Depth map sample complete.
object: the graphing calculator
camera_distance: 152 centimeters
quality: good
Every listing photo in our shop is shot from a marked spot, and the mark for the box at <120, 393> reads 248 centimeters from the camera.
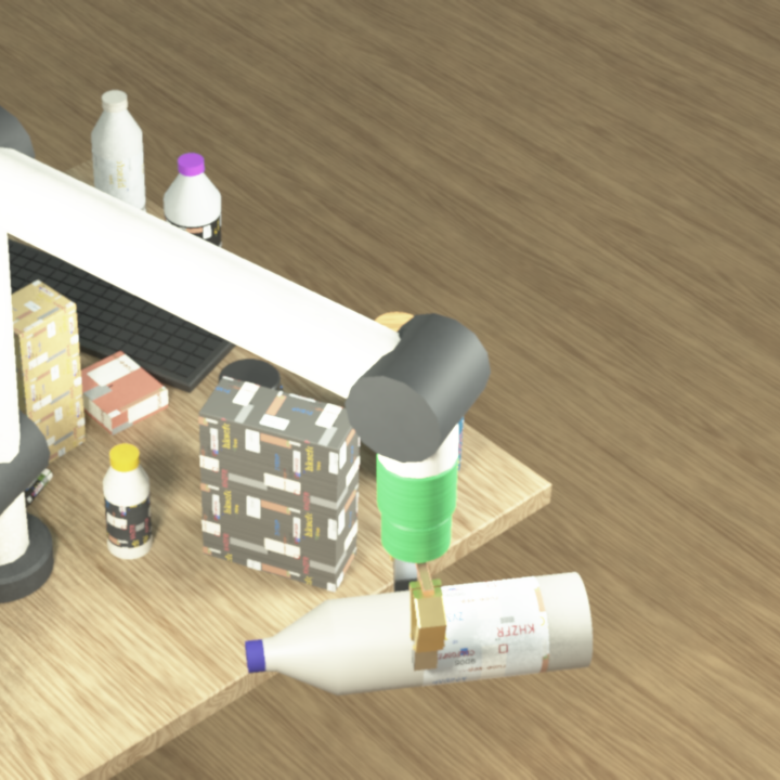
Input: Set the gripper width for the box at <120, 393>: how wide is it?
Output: 9 centimeters
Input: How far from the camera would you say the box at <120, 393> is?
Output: 248 centimeters
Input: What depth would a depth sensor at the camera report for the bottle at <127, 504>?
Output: 226 centimeters
